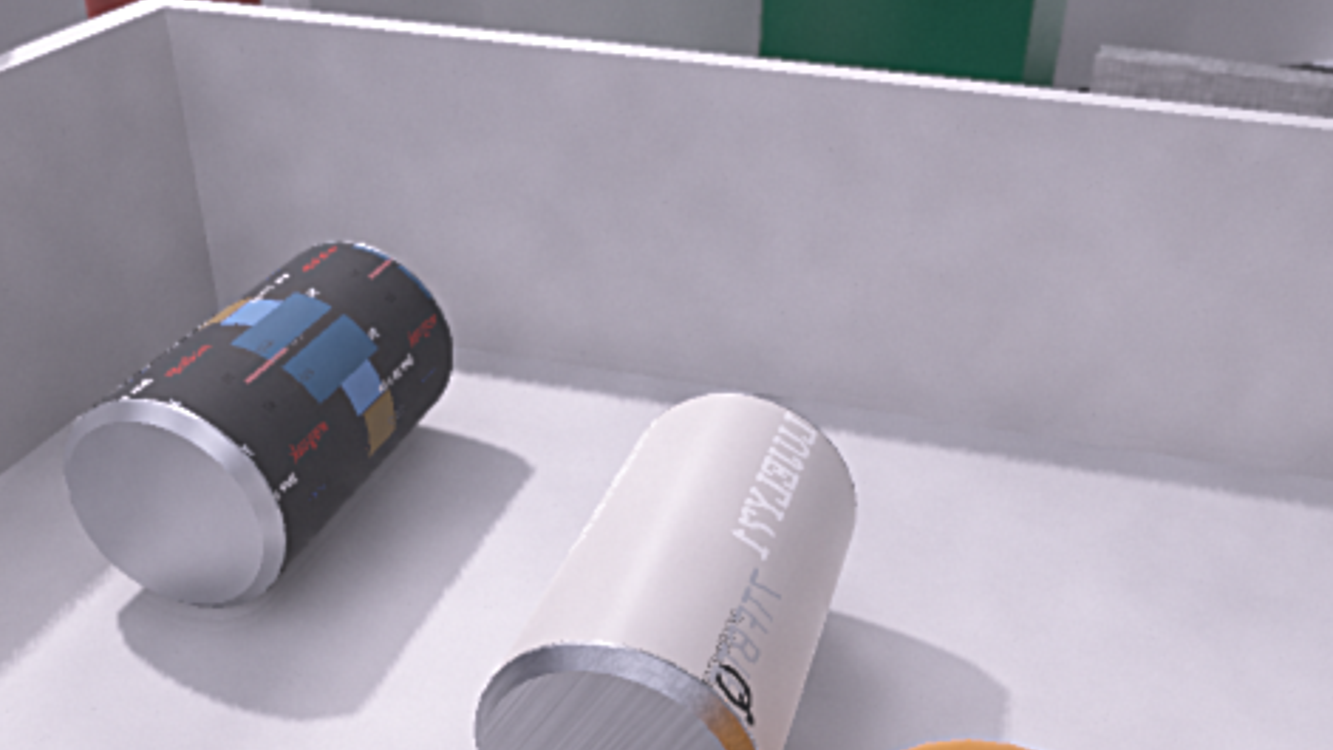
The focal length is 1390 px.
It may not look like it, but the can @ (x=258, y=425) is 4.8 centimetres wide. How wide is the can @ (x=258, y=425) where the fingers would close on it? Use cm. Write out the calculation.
True span ≈ 4.8 cm (from the question)
So the width is 4.8 cm.
